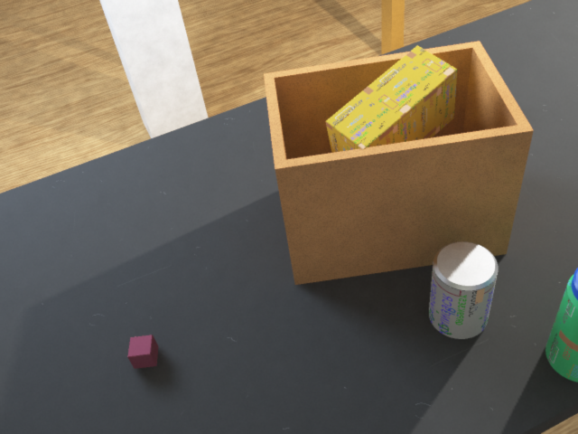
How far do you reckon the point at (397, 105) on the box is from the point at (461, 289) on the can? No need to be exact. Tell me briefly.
roughly 0.23 m
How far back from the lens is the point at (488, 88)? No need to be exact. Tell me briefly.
The camera is 0.8 m from the point at (488, 88).
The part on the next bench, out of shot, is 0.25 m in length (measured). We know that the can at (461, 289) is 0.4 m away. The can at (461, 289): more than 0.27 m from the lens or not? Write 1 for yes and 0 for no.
1
